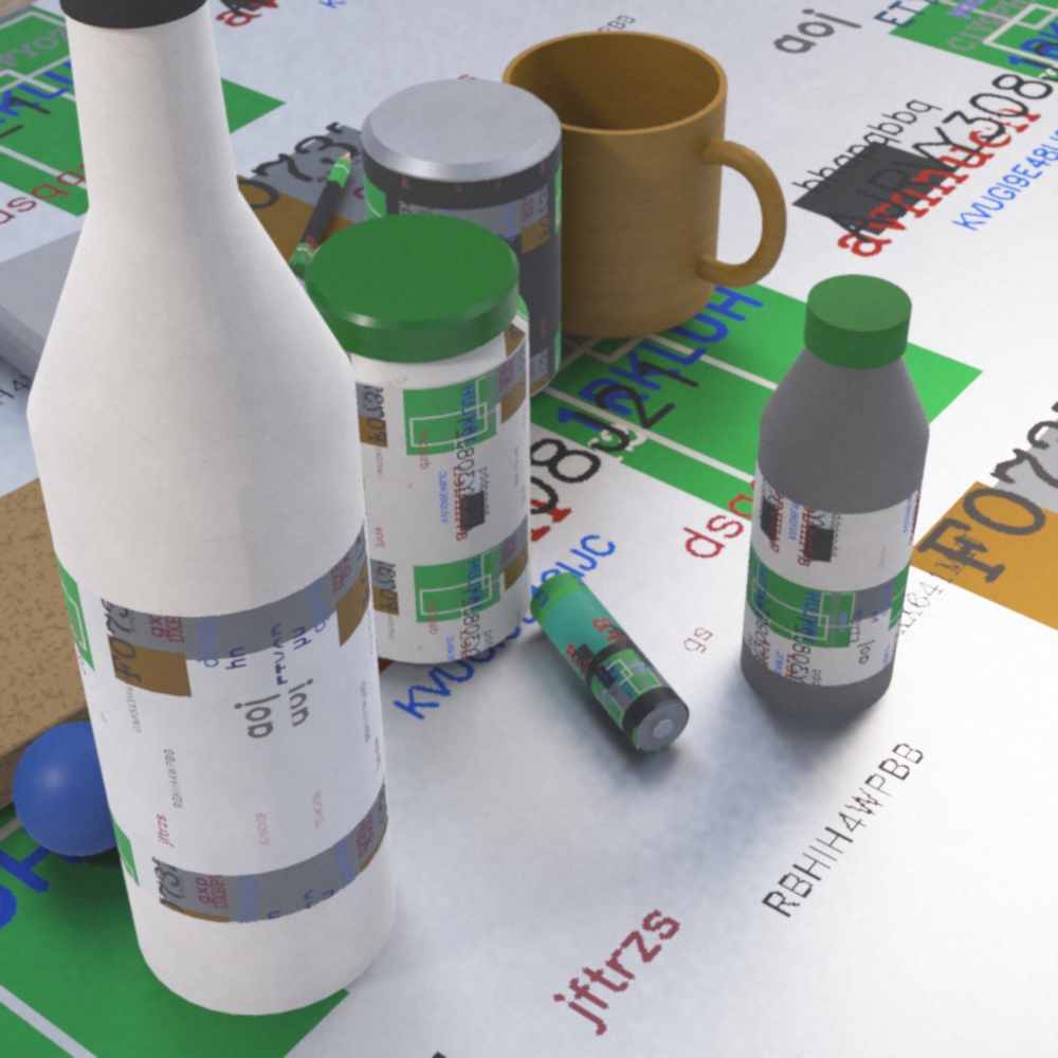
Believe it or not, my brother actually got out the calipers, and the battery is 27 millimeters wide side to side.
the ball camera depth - 742 millimeters
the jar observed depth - 768 millimeters
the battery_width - 27 millimeters
